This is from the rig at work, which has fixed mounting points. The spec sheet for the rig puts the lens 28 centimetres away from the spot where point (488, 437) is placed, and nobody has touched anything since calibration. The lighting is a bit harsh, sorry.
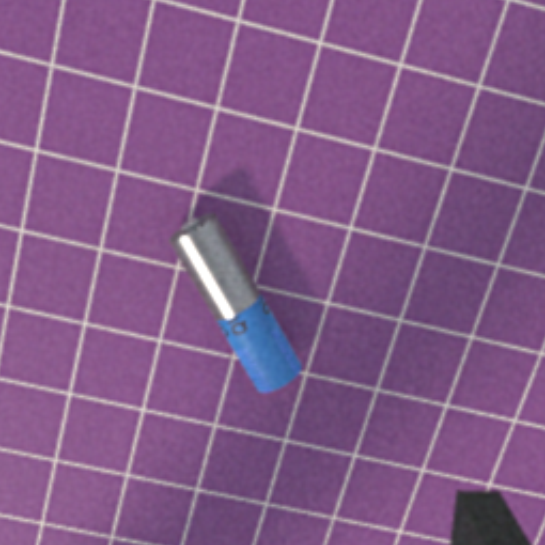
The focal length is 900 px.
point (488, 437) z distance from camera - 28 centimetres
